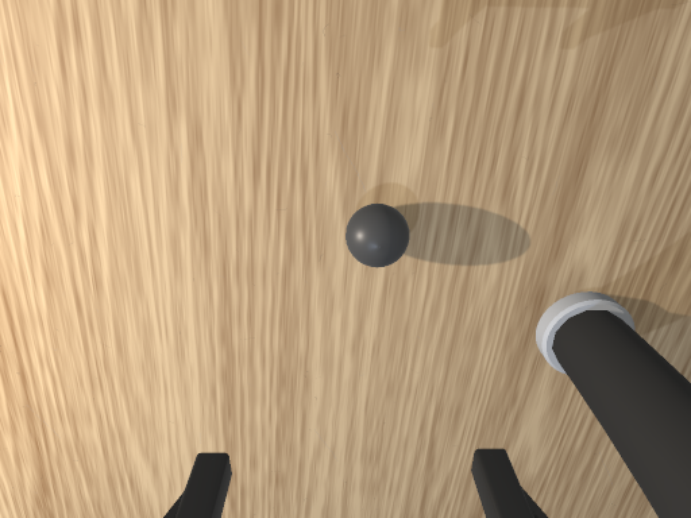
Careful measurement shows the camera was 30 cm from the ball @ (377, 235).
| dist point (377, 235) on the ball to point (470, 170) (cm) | 9.4 |
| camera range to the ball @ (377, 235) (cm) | 30 |
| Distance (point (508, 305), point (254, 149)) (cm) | 25 |
